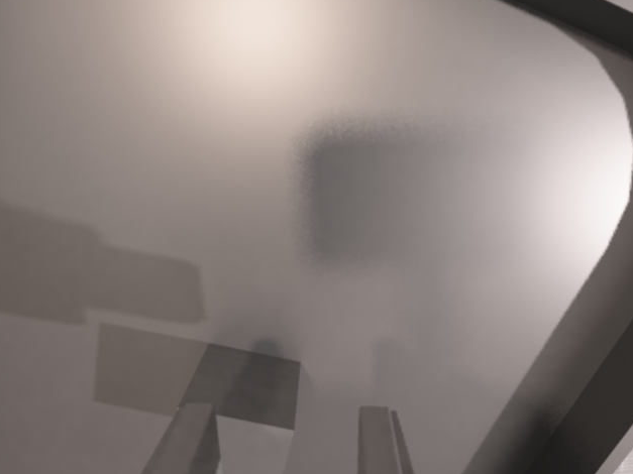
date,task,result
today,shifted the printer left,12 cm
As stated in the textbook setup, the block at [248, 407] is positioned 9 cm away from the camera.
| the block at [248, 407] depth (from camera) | 9 cm |
